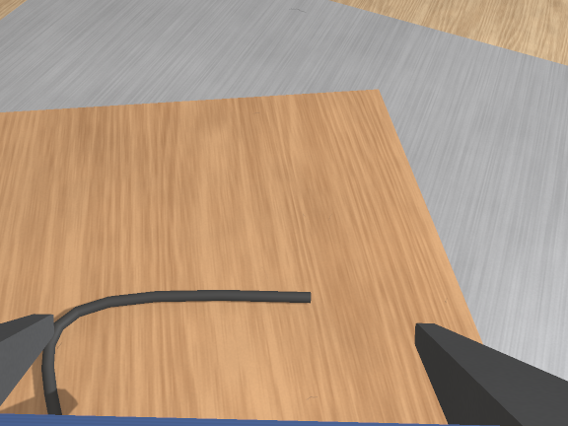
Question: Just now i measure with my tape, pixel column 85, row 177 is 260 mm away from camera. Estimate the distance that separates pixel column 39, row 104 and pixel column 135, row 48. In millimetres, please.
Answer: 63

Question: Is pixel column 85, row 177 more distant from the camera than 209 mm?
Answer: Yes.

